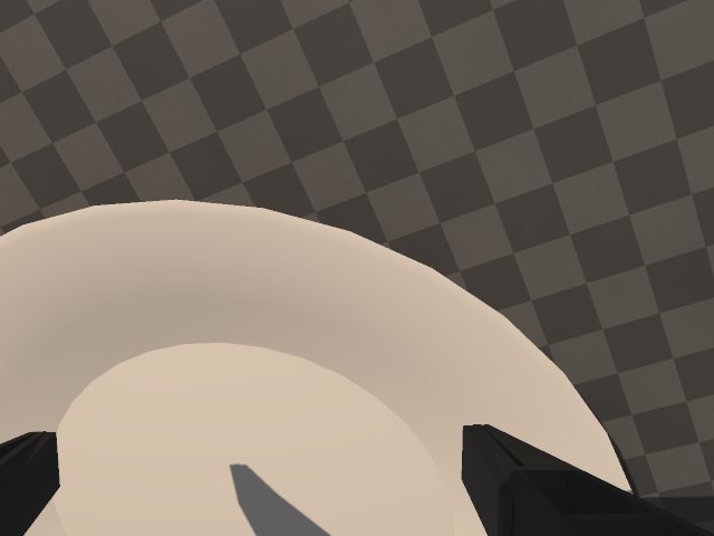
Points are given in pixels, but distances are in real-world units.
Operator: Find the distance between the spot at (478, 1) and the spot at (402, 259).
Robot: 2.2 in.
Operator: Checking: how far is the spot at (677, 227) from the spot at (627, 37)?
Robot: 1.7 in.
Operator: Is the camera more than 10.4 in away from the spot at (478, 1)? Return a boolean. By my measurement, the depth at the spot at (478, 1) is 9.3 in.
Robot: False.
